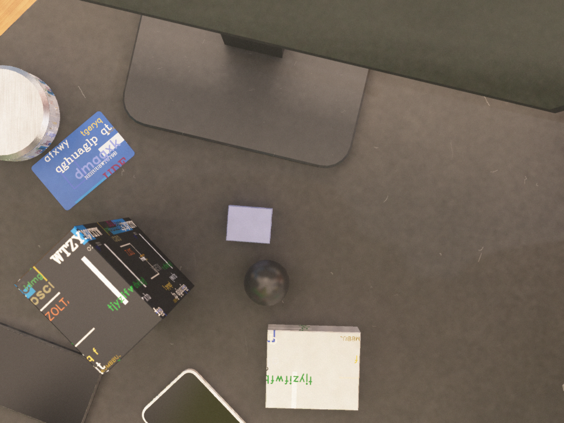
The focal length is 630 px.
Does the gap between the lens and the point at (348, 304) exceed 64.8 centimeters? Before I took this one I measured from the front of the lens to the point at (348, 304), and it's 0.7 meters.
Yep.
